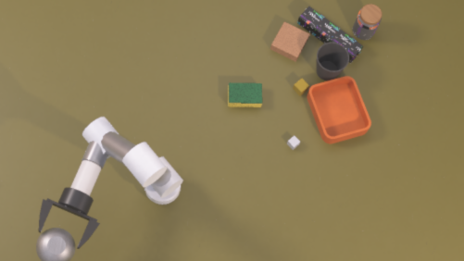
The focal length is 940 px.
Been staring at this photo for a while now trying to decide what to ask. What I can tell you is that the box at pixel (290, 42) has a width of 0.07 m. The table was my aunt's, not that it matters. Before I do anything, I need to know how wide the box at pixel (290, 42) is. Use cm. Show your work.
True span ≈ 7.0 cm (from the question)
Answer: 7.0 cm
